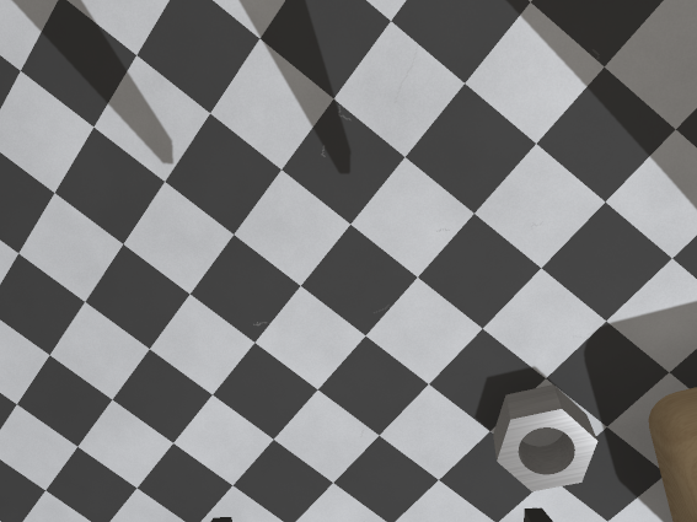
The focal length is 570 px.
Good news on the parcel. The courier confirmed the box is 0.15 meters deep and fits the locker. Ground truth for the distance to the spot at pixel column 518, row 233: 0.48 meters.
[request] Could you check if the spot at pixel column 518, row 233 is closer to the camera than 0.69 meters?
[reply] Yes
